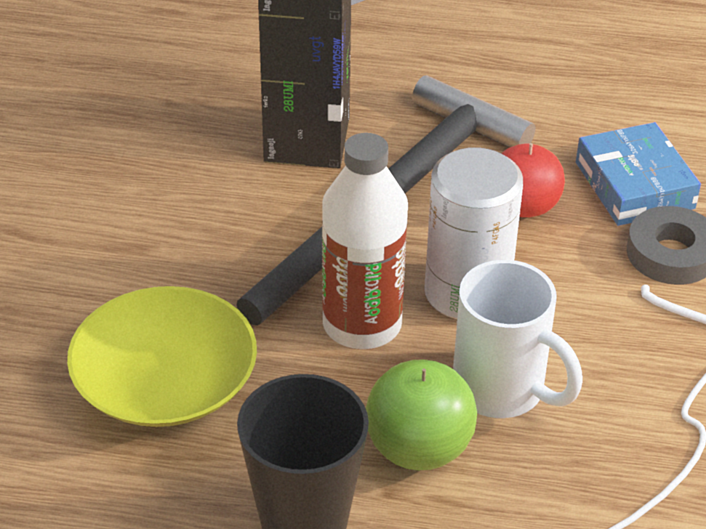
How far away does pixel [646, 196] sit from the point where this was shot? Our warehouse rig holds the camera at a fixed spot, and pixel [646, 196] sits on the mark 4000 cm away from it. 4000 cm can't be right. It looks like about 126.8 cm.
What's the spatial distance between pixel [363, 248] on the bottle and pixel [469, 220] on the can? ~8 cm.
